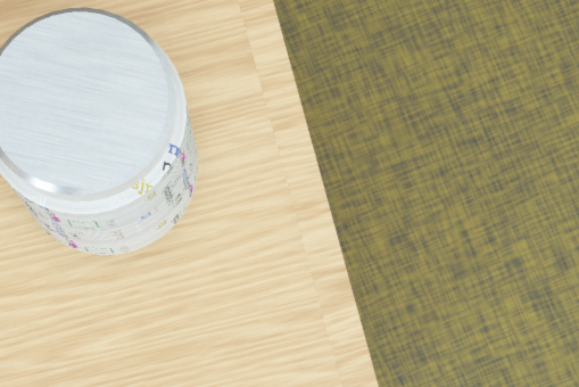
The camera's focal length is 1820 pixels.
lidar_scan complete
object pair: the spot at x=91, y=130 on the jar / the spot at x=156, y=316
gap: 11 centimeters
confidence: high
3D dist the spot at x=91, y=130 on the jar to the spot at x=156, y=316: 11 centimeters.
